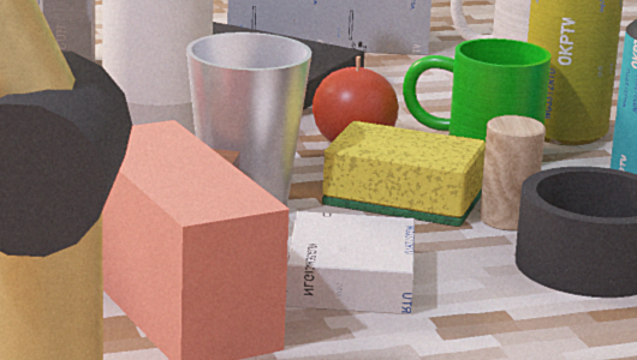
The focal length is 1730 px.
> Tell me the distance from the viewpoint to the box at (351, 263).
99.1 cm
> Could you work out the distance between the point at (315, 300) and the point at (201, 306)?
10.3 cm
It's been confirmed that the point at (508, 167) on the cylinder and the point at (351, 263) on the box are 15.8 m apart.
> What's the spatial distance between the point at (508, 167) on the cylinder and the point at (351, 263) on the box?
About 15.8 cm, going by the photo. Is 15.8 m a typo?
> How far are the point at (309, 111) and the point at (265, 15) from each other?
16.2 cm
